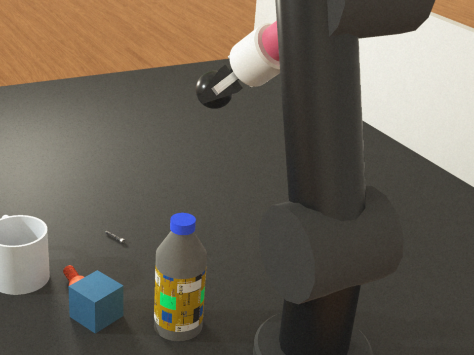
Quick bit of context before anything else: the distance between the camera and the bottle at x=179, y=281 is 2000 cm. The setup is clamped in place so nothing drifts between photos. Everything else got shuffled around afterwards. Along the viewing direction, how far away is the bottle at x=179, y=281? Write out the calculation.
2000 cm can't be right, so I'll go by the picture.
True size ~ 6.1 cm
Endpoints: (155, 276), (205, 277)
Apparent size = sqrt((205 - 155)**2 + (277 - 276)**2) = 50 px
Focal length ~ 740 px
Distance from the camera = focal length * true size / apparent size = 740 * 6.1 / 50 = 90.3 cm
